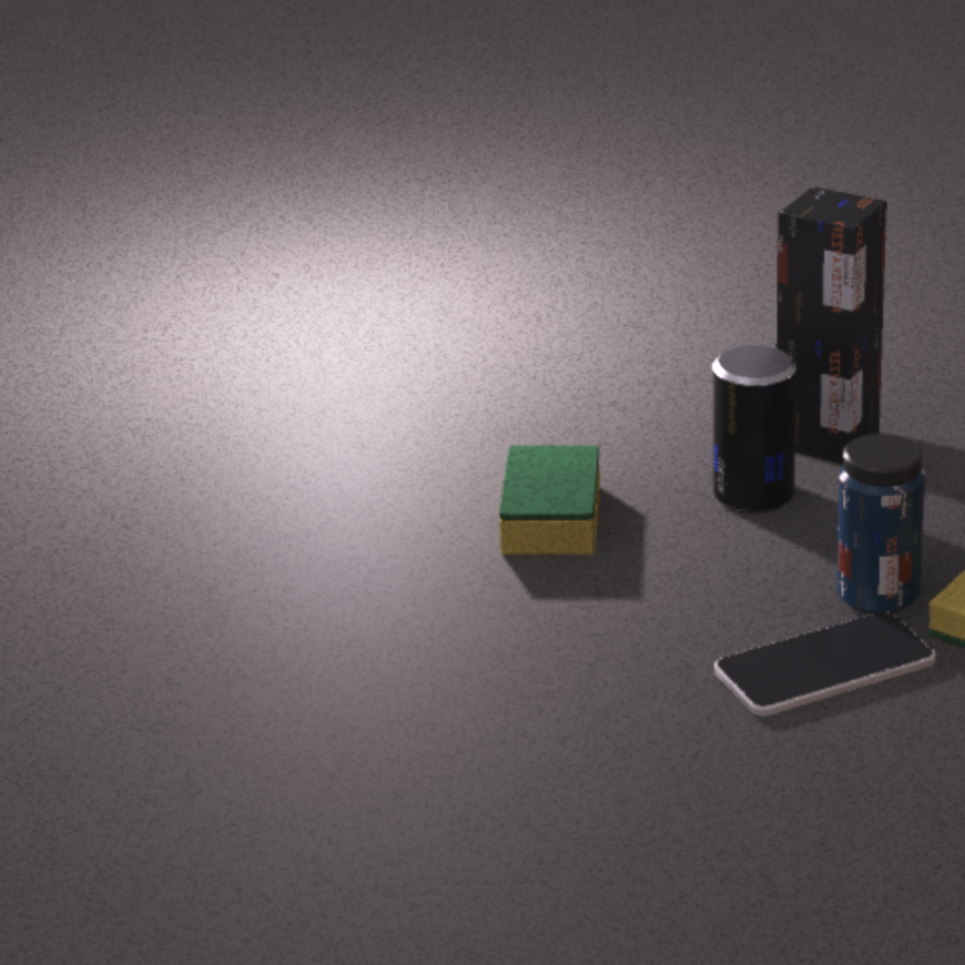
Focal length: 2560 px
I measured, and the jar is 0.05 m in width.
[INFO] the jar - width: 0.05 m
